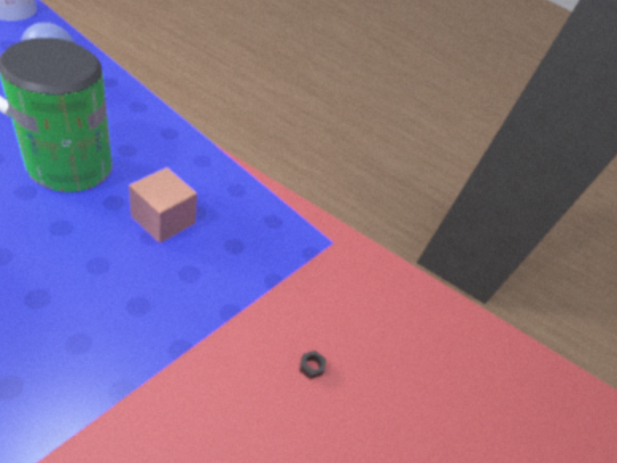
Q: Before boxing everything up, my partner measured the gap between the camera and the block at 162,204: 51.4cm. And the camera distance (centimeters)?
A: 51.4cm
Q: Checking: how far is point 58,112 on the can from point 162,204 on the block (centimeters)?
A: approx. 12.3cm
